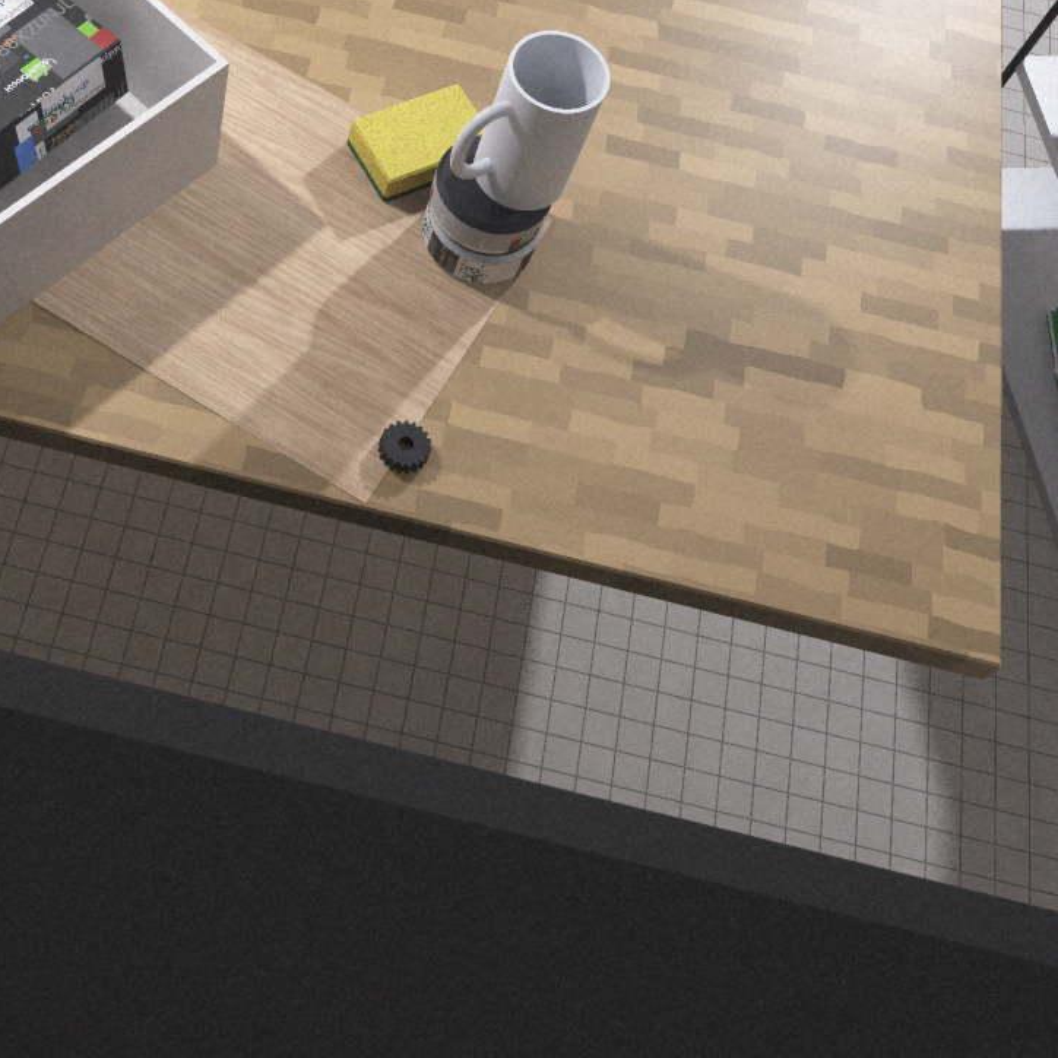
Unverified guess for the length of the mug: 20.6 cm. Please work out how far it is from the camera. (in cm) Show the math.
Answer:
Real size ≈ 12.5 cm
Edges: (490, 196), (586, 42)
Apparent size = √((586 − 490)² + (196 − 42)²) = 181 px
Focal length ≈ 1710 px
Distance = focal length × real size / apparent size = 1710 × 12.5 / 181 = 118.1 cm
